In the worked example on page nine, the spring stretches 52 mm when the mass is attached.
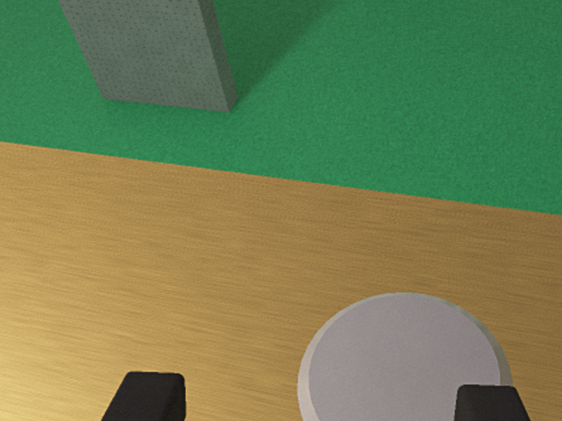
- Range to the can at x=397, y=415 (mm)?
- The depth is 193 mm.
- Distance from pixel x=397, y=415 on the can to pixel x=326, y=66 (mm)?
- roughly 1710 mm
